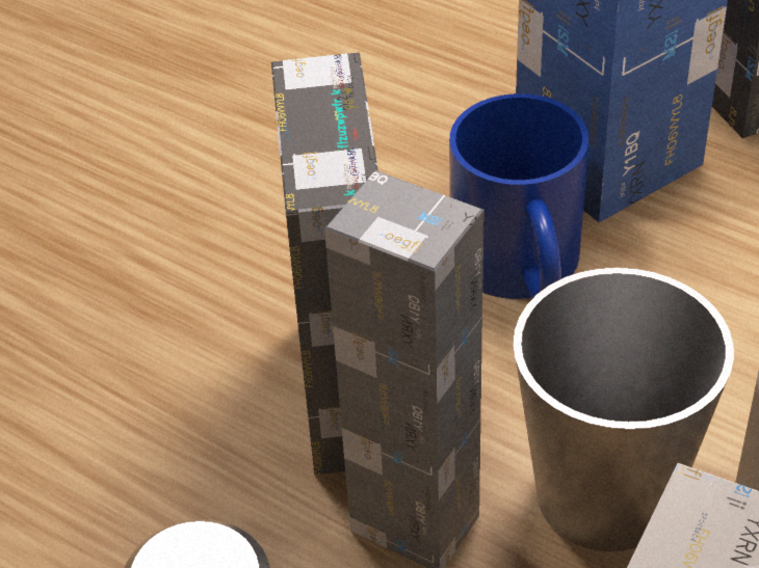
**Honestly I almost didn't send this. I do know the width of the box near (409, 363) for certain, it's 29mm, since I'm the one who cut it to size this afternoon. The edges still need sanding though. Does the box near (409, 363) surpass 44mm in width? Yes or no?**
no

